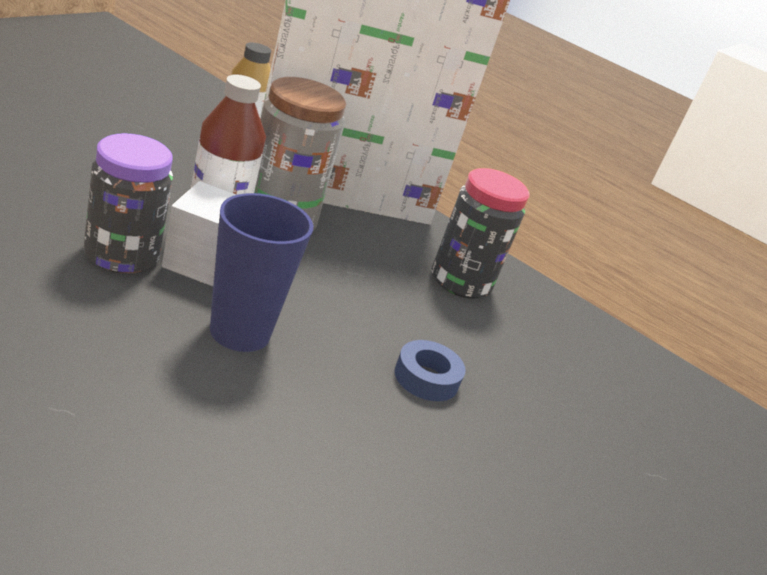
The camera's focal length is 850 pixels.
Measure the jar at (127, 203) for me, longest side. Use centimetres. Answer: 11.8 centimetres
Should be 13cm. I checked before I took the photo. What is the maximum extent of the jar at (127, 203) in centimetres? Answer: 13 centimetres
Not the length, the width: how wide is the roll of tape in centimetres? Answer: 6.1 centimetres
